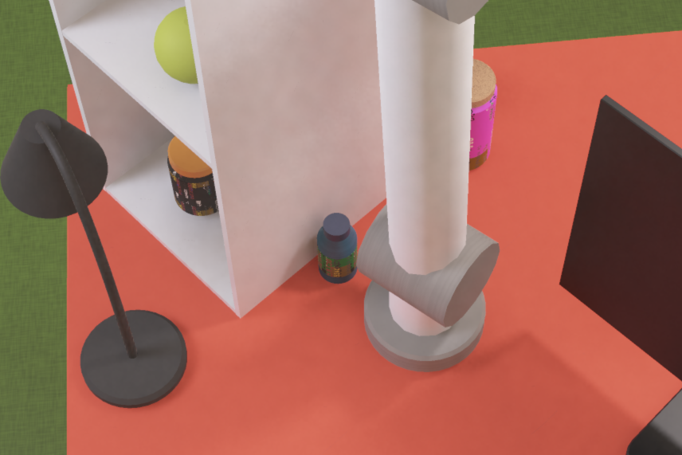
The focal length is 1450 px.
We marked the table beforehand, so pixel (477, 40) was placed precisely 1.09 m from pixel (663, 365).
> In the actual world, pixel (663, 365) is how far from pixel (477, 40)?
1.09 m.
